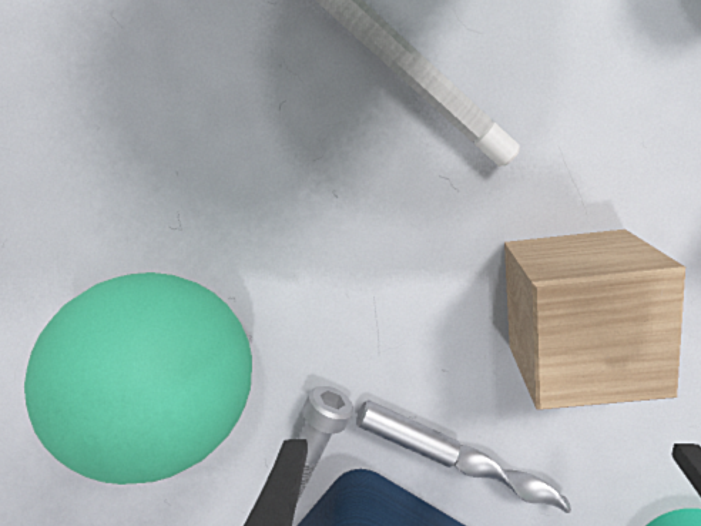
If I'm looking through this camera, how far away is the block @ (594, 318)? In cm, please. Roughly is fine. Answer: 15 cm
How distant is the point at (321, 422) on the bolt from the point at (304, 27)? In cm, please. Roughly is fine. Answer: 14 cm
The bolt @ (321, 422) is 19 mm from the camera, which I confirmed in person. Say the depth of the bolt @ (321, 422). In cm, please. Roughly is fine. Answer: Roughly 19 cm. The 19 mm figure must have the wrong number or unit.
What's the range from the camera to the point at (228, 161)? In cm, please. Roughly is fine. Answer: 18 cm
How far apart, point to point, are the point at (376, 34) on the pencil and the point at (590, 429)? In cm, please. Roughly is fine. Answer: 17 cm
